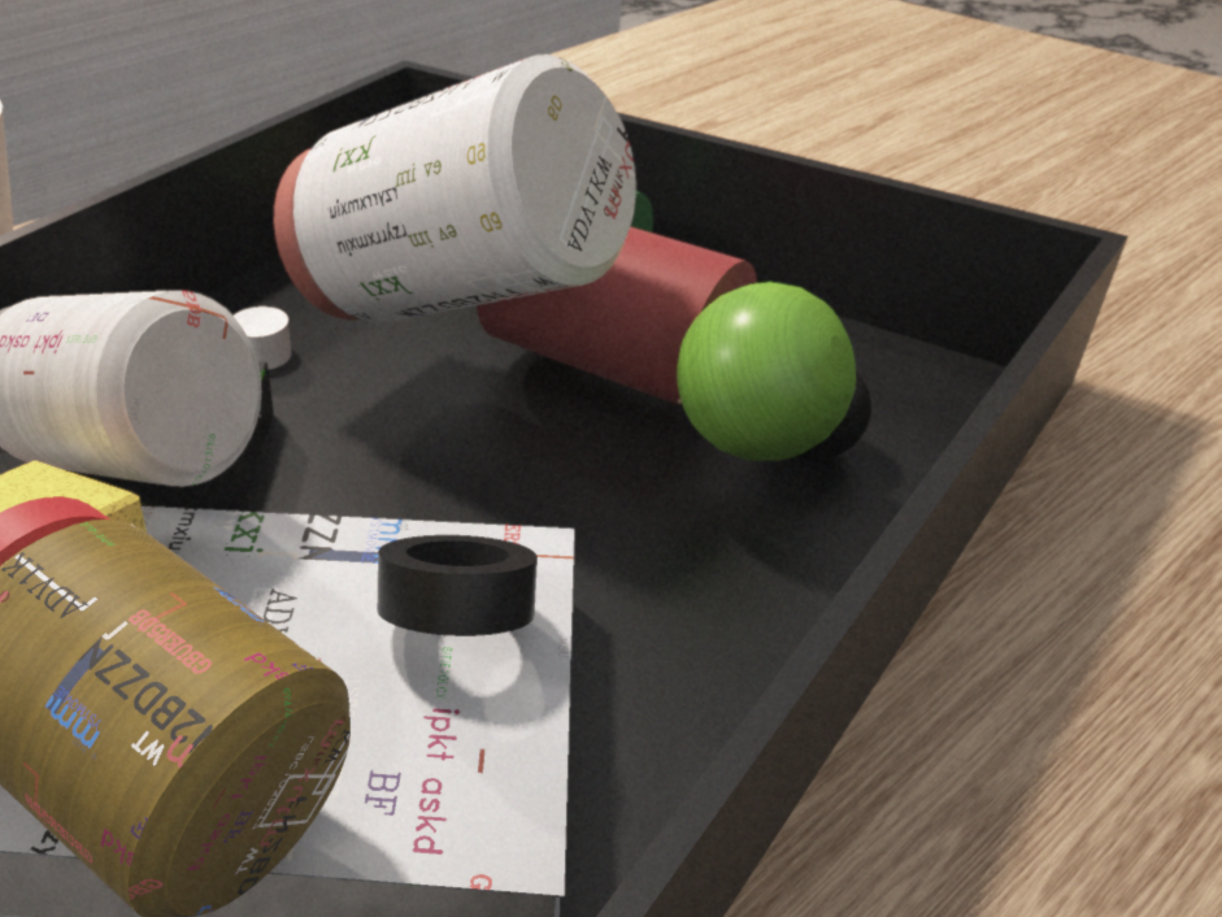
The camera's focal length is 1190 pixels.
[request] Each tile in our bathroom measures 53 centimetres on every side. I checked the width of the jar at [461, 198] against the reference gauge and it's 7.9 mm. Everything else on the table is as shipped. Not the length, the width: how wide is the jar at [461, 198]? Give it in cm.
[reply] That 7.9 mm doesn't fit this picture. I'd estimate 7.9 centimetres.
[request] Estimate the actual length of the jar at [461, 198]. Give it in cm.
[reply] 15.1 centimetres.
